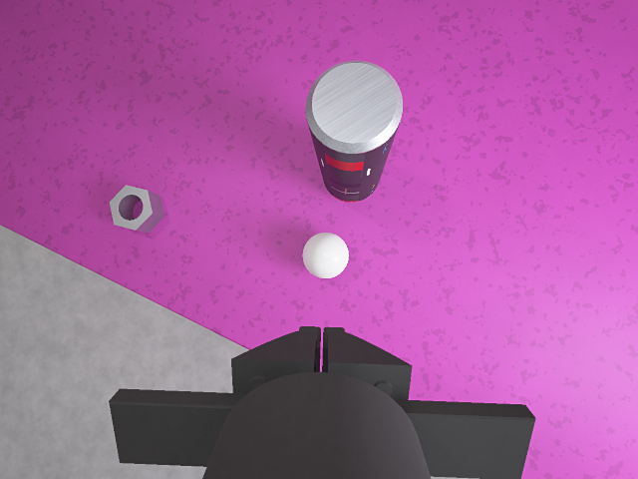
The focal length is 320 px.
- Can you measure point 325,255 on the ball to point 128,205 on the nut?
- about 20.2 cm
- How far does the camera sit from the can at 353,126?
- about 17.2 cm
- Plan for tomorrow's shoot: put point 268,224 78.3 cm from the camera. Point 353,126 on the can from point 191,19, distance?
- about 28 cm
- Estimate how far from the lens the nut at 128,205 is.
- about 31.4 cm
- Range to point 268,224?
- about 30.9 cm
